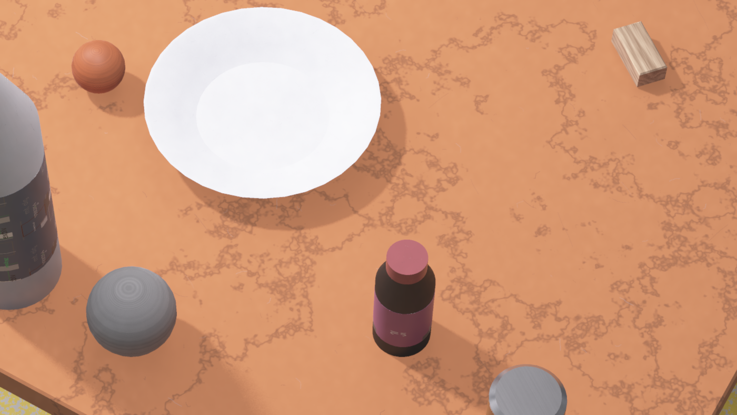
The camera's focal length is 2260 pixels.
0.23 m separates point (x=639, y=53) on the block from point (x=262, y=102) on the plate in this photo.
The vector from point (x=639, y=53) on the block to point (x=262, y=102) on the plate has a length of 0.23 m.
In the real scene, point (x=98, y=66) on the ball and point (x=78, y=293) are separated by 0.14 m, point to point.
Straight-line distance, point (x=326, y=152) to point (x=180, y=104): 0.09 m.
